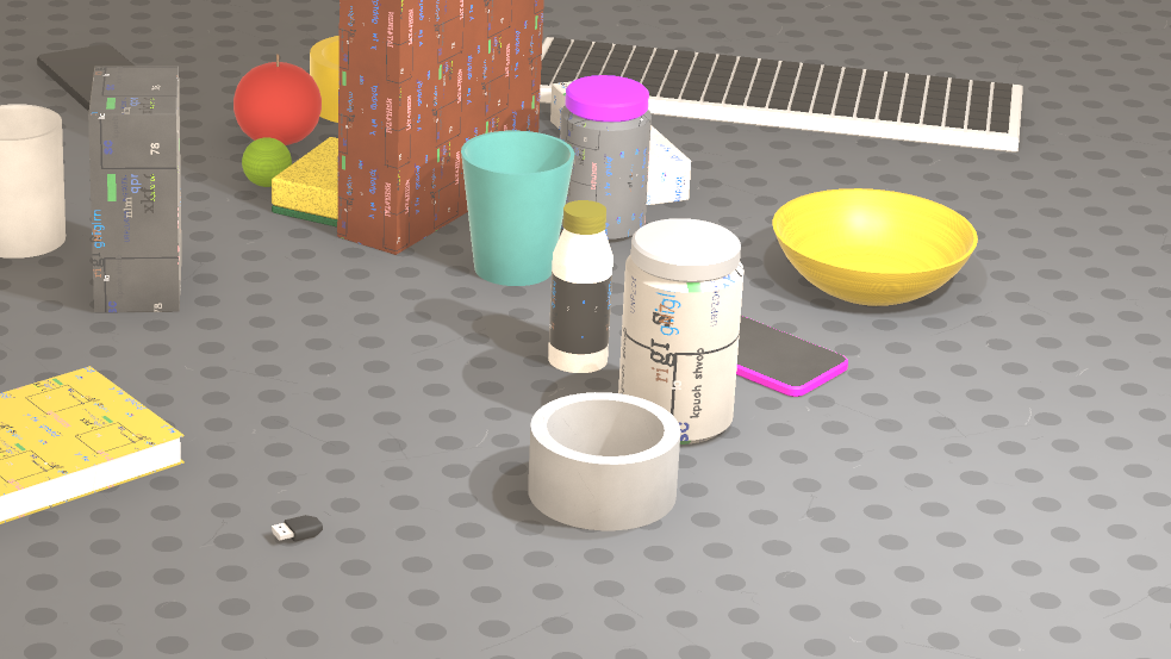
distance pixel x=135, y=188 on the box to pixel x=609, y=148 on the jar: 0.37m
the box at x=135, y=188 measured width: 0.06m
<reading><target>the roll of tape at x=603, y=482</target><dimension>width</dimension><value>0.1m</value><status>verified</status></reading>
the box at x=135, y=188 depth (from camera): 2.08m
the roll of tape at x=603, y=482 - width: 0.1m
